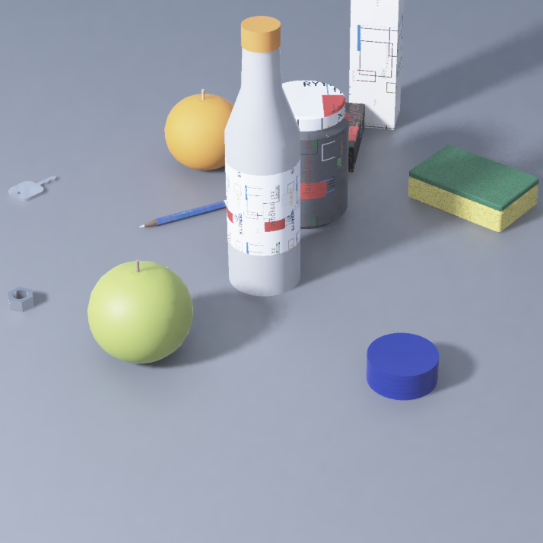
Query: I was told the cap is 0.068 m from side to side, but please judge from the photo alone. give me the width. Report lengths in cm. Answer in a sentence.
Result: The cap has a width of 5.3 centimetres.
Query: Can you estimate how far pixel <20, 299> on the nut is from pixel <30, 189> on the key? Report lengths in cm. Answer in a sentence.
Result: Going straight from pixel <30, 189> on the key to pixel <20, 299> on the nut covers 18.5 centimetres.
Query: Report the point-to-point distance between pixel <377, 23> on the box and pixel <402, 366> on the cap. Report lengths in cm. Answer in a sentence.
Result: Between pixel <377, 23> on the box and pixel <402, 366> on the cap, the distance is 42.1 centimetres.
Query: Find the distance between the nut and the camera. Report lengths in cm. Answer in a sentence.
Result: The distance from the camera to the nut is 121.3 centimetres.
